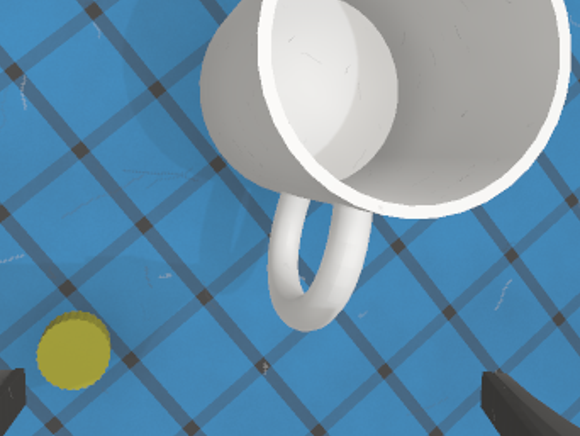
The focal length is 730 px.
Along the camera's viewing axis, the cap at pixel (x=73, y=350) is 23.7 centimeters out.
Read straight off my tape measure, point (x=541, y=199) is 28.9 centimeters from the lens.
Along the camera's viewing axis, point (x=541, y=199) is 28.9 centimeters out.
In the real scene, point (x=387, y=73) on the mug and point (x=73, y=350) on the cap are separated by 14.6 centimeters, point to point.
